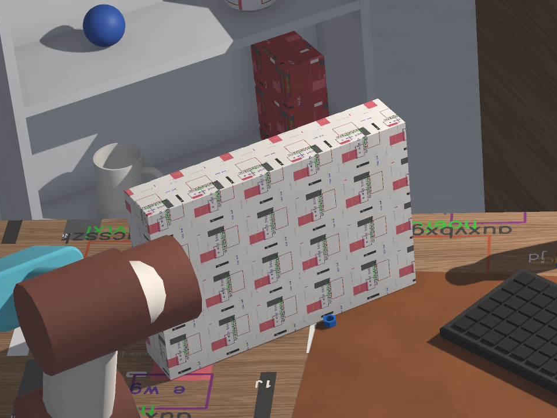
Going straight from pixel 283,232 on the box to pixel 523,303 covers 26 cm.
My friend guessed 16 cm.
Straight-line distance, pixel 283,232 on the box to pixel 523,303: 26 cm.
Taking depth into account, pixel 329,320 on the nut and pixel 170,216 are 25 cm apart.
